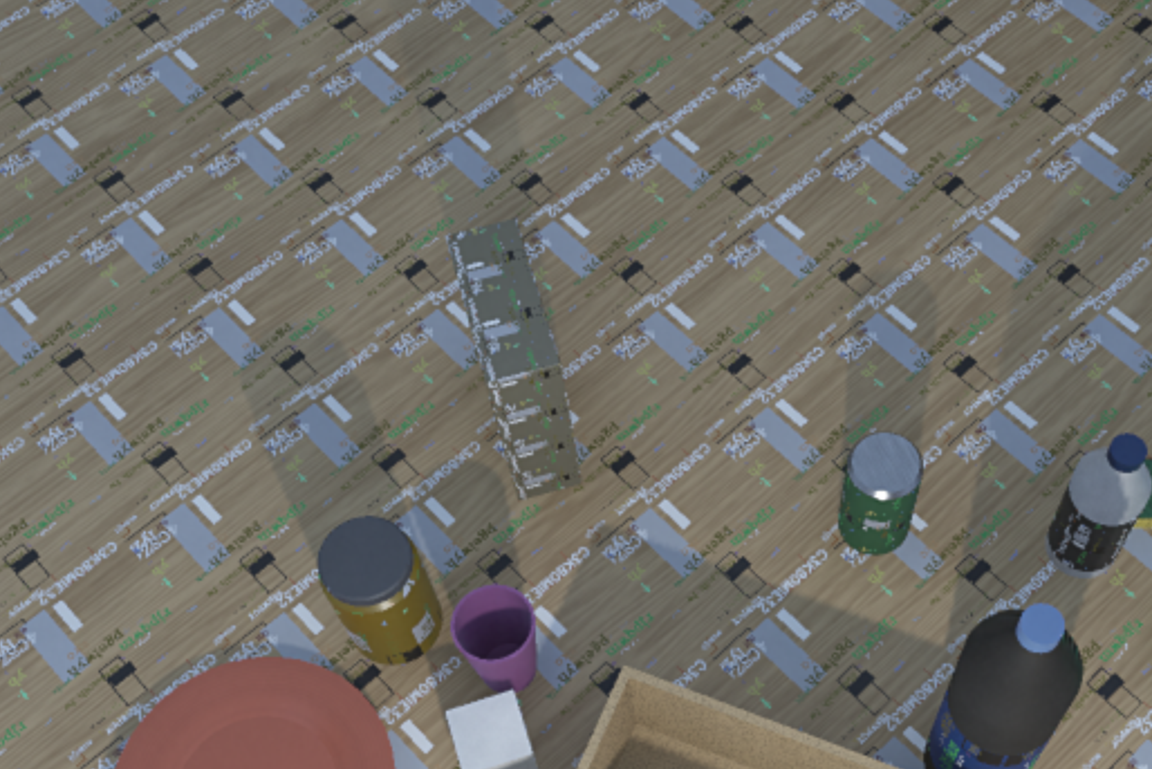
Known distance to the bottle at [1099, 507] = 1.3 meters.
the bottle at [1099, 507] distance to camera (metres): 1.3
